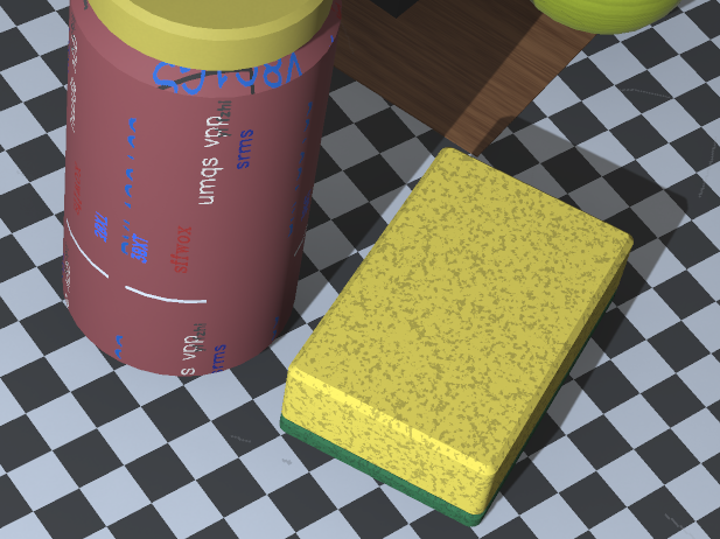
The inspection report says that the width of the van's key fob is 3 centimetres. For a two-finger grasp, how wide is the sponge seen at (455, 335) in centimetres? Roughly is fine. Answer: approximately 7 centimetres
